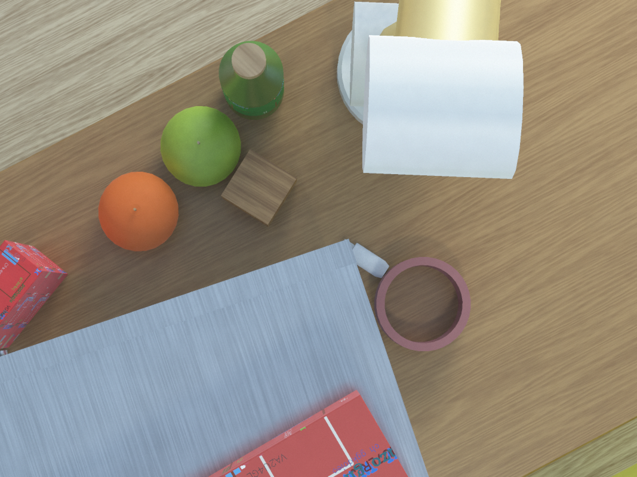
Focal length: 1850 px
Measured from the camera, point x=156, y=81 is 2.59 meters away.
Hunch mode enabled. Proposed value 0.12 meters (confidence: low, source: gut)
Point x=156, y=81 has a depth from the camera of 2.59 meters.
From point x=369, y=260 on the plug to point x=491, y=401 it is 0.19 meters.
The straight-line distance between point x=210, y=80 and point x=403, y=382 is 0.36 meters.
